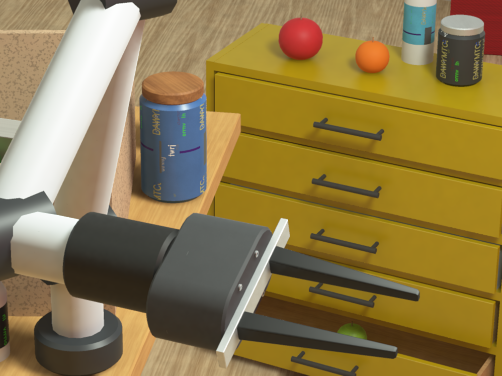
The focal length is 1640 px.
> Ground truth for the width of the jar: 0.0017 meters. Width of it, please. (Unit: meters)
0.0017 meters can't be right. It looks like about 0.08 meters.
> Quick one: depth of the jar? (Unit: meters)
~1.91 meters.
